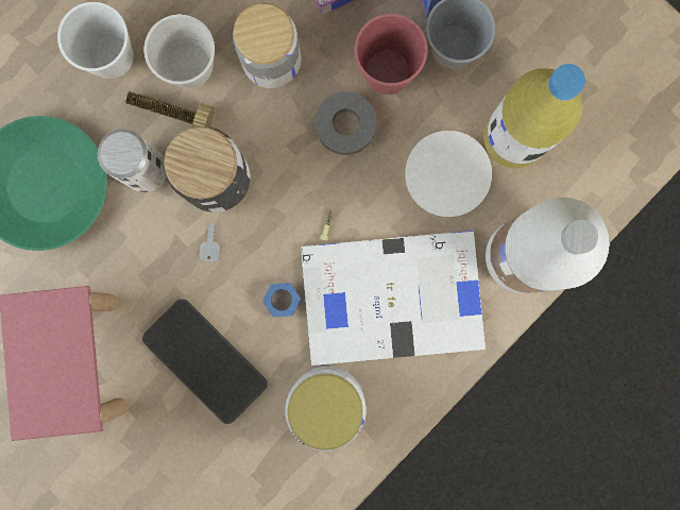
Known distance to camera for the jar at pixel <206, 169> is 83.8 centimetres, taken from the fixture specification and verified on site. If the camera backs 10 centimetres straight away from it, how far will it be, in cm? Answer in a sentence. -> It works out to 93.8 centimetres.
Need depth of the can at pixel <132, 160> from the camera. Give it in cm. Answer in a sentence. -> The can at pixel <132, 160> sits 83.8 centimetres from the camera.
